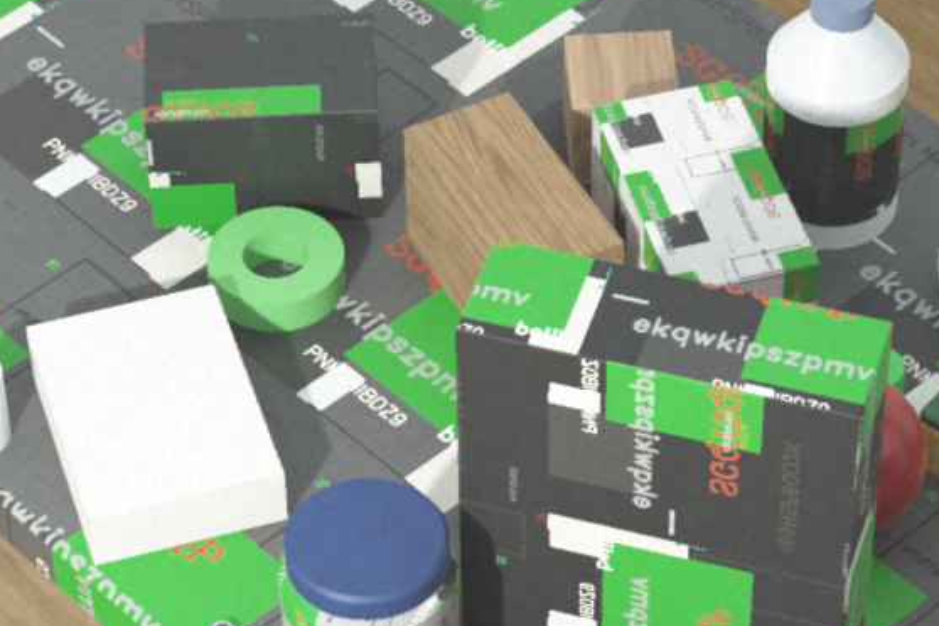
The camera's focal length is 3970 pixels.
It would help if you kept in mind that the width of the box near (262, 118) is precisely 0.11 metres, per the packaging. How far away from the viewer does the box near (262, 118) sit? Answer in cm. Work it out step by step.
Actual size = 11.0 cm (as stated)
Edge pixels: (145, 125), (376, 115)
Apparent size = √((376 - 145)² + (125 - 115)²) = 231 px
Depth = focal length × actual size / apparent size = 3970 × 11.0 / 231 = 189.0 cm
